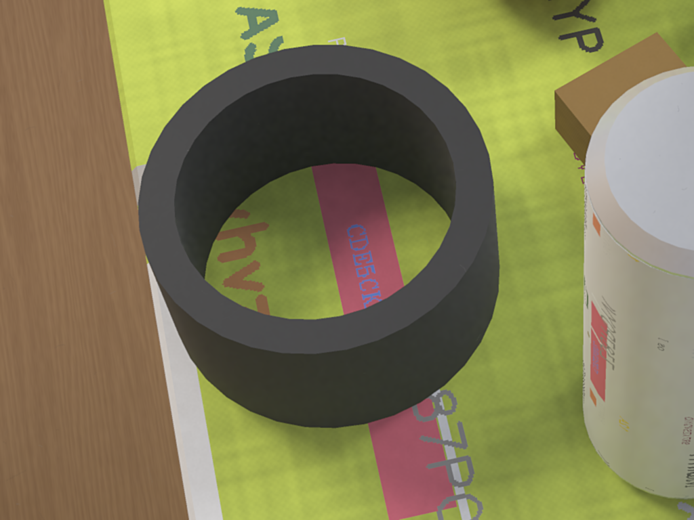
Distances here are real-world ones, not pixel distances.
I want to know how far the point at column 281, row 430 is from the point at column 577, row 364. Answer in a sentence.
The direct distance between the point at column 281, row 430 and the point at column 577, row 364 works out to 8.4 centimetres.
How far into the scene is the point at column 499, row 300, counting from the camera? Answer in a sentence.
Relative to the camera, the point at column 499, row 300 sits at a depth of 54.5 centimetres.
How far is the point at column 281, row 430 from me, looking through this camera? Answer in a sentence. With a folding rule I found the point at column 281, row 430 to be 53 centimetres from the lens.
Along the camera's viewing axis, the point at column 281, row 430 is 53 centimetres out.
